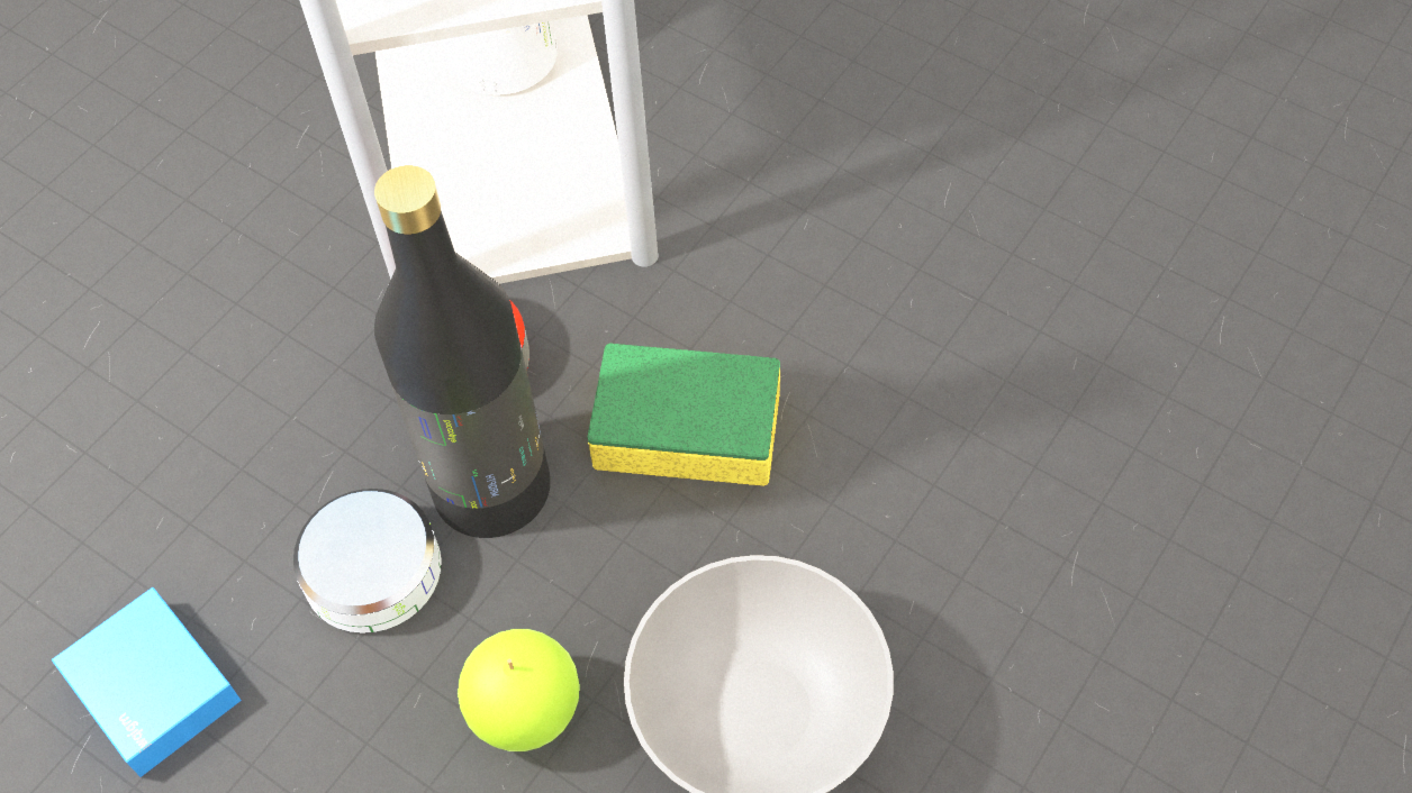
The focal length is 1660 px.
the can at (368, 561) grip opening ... 8.3 centimeters
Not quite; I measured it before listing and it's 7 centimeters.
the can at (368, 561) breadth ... 7 centimeters
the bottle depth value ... 75 centimeters
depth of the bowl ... 83.4 centimeters
